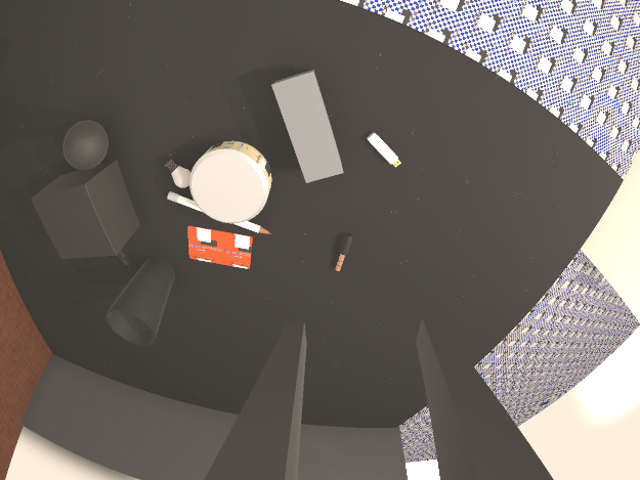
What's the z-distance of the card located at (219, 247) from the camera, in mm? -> 375 millimetres
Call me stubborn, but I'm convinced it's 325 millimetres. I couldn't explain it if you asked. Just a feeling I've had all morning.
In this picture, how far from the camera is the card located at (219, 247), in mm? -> 375 millimetres
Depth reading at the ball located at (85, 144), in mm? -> 237 millimetres
